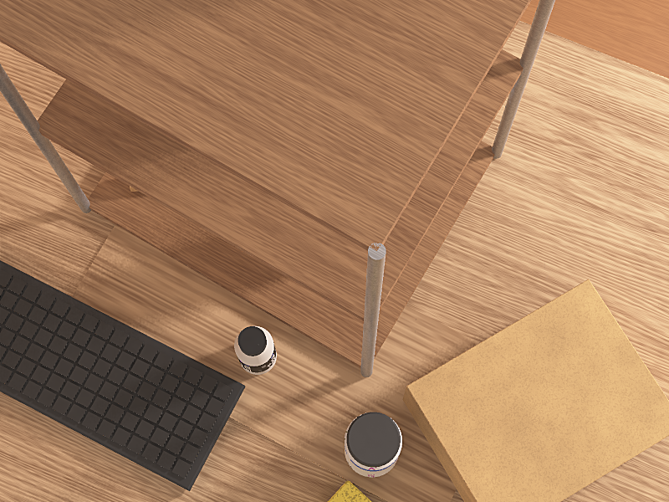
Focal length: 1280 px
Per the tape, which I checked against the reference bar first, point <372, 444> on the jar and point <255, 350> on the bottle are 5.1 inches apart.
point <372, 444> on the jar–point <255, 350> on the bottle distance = 5.1 inches
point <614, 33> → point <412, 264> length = 30.5 inches
